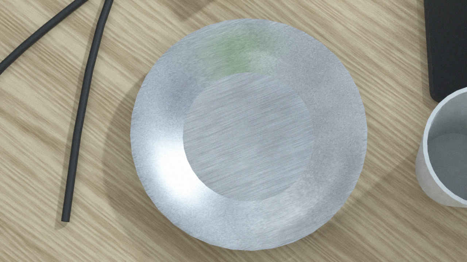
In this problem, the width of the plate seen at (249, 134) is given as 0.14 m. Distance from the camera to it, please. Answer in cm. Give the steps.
True span ≈ 14.0 cm (given)
Edges: (130, 127), (366, 141)
Apparent span = √((366 - 130)² + (141 - 127)²) = 236 px
Focal length ≈ 930 px
Depth = focal length × true span / apparent span = 930 × 14.0 / 236 = 55.2 cm
